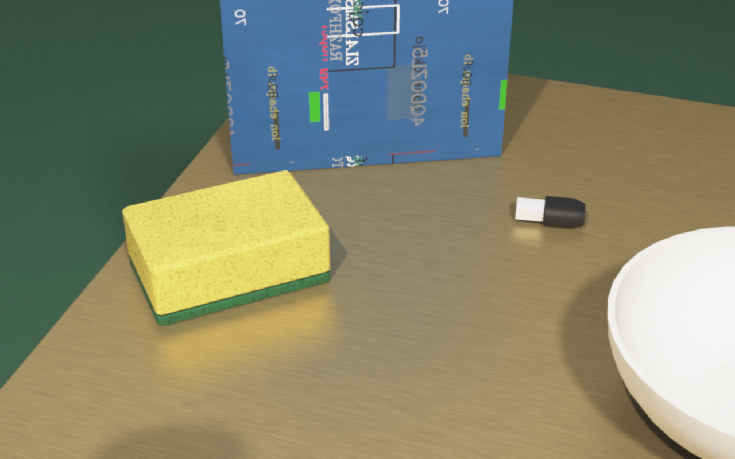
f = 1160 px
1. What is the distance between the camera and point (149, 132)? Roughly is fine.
about 198 cm
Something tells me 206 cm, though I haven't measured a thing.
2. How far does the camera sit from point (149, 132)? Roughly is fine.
about 198 cm
